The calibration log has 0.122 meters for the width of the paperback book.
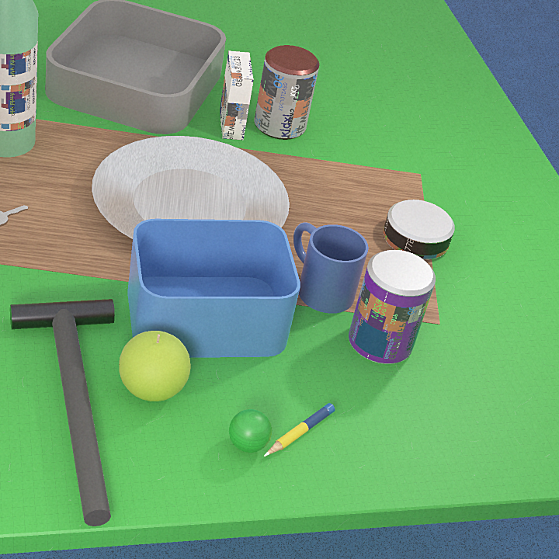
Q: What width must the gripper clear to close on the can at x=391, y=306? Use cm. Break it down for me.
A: Depth: about 120.8 cm
Opposite edges: (358, 296), (422, 317)
Size in the image = sqrt((422 - 358)^2 + (317 - 296)^2) = 67 px
Focal length: about 1130 px
Actual size = depth * size in the image / focal length = 120.8 * 67 / 1130 = 7.2 cm
